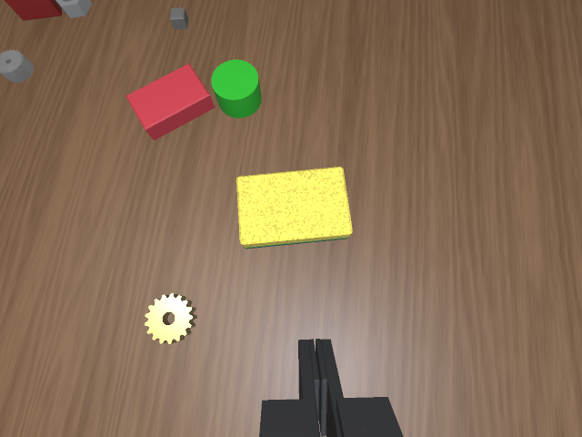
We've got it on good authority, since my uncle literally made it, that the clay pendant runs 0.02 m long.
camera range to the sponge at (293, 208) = 0.315 m.
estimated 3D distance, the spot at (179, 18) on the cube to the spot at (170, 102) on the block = 0.118 m.
